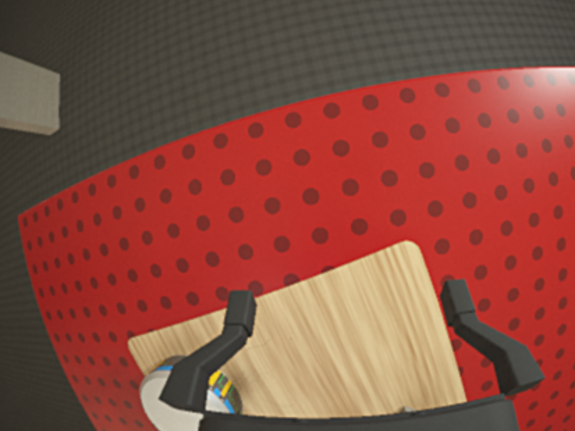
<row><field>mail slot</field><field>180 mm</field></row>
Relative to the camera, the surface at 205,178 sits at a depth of 211 mm.
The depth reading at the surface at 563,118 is 158 mm.
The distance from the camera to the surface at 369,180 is 191 mm.
